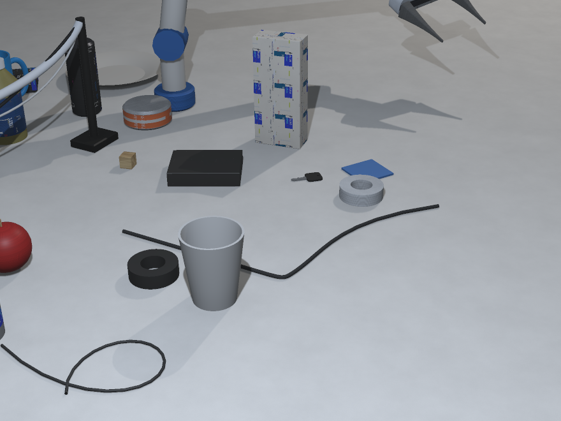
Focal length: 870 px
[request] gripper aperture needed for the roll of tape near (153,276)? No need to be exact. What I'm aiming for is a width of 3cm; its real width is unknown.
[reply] ~6cm.
